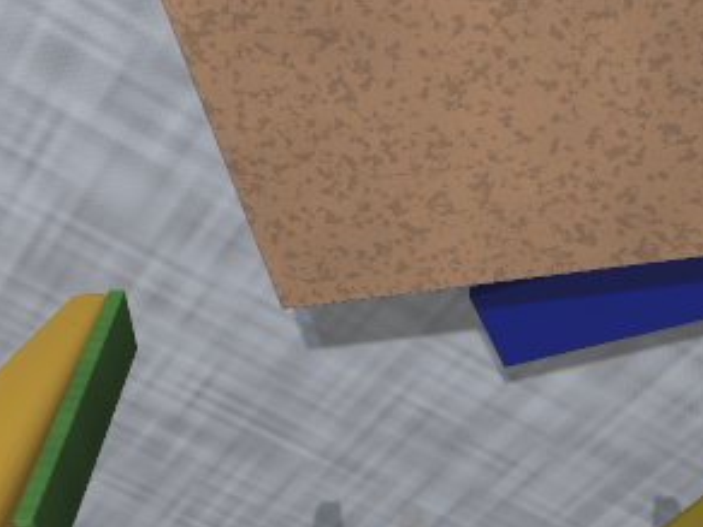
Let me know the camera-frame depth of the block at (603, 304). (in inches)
Close to 12.2 in.
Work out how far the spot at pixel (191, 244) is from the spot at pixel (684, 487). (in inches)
Around 6.9 in.
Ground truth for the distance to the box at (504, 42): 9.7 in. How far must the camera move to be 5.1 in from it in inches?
Going by the figure you gave, it's 4.6 in.
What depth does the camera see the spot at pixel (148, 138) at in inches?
The camera is 12.5 in from the spot at pixel (148, 138).
